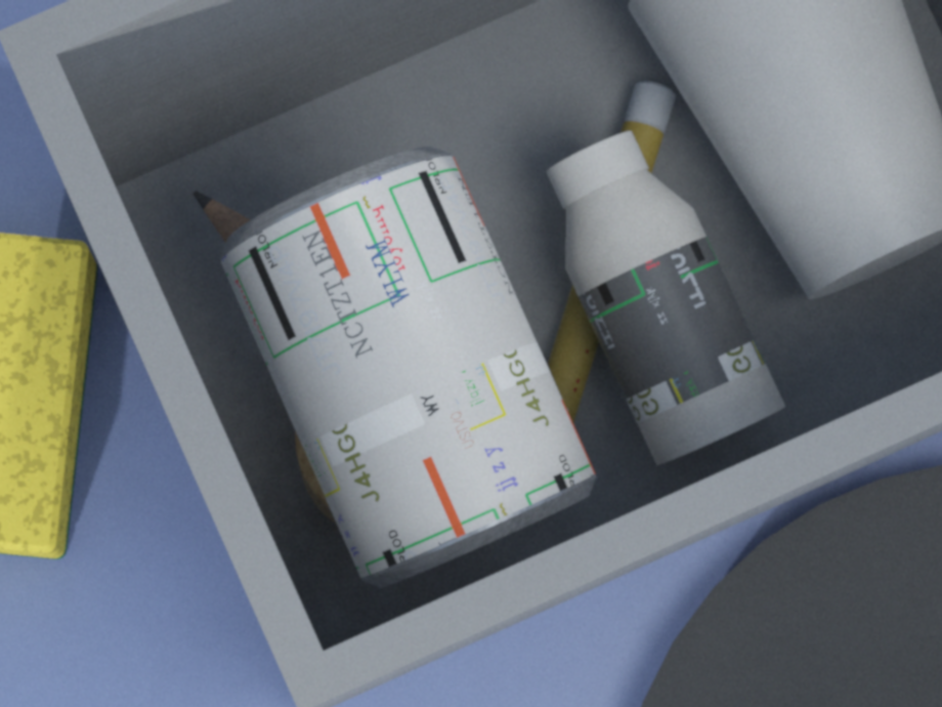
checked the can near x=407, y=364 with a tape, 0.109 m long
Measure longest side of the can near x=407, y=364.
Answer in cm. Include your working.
Actual span ~ 10.9 cm (your figure)
No estimate is needed, so the answer is 10.9 cm.
